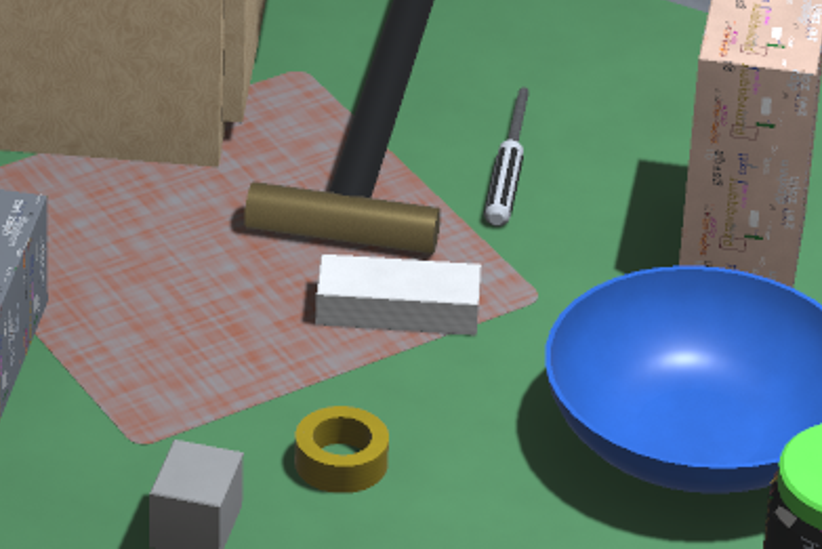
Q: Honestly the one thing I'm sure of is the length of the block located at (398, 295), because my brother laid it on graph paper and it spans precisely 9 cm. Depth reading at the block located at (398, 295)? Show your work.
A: Actual span = 9.0 cm (given)
Edges: (319, 289), (478, 299)
Apparent span = √((478 − 319)² + (299 − 289)²) = 159 px
Focal length ≈ 4280 px
Distance from the camera = focal length × actual span ÷ apparent span = 4280 × 9.0 ÷ 159 = 242.3 cm
